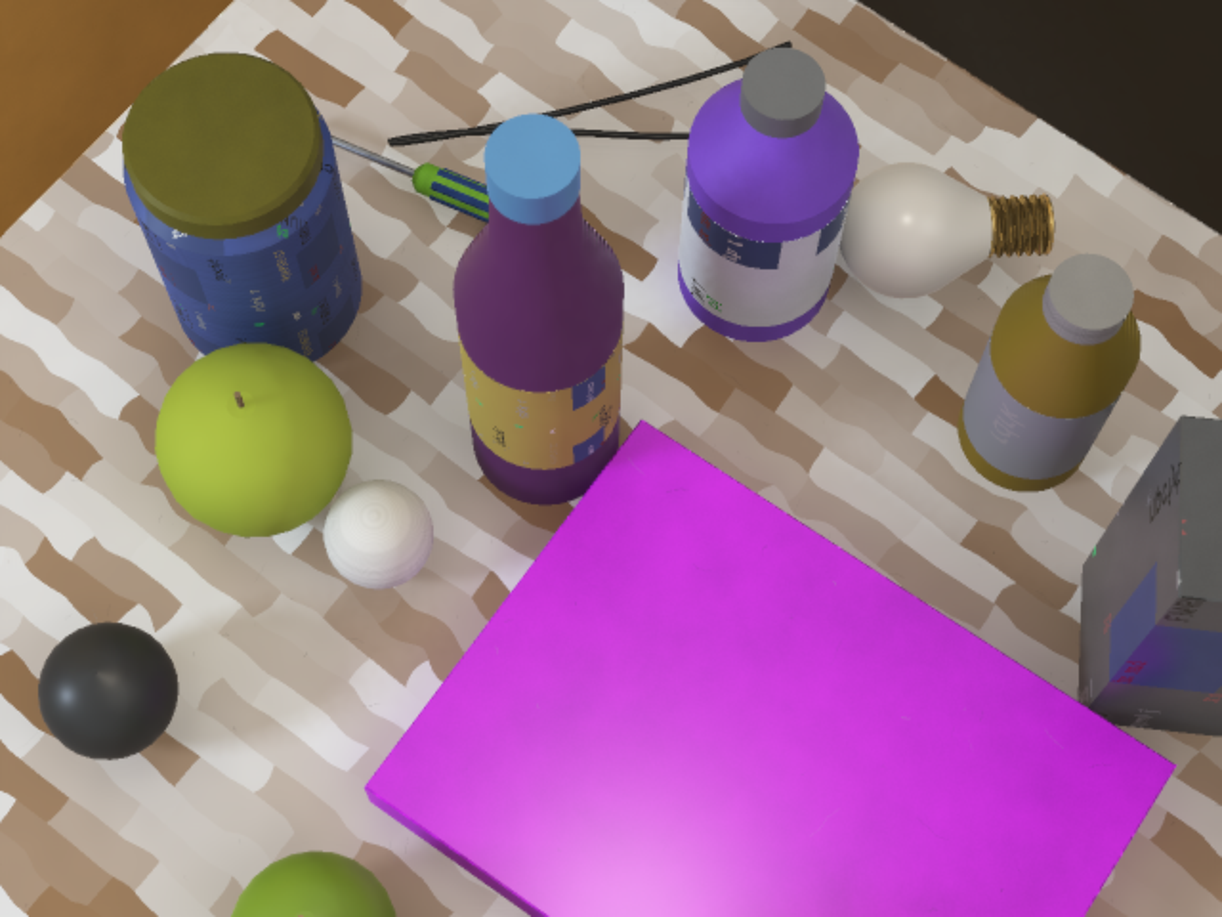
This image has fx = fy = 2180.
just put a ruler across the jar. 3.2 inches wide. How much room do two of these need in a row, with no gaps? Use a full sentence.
Going by the figure you gave, it's 6.4 inches.
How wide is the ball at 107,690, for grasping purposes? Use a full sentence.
For the ball at 107,690, the width is 2.1 inches.
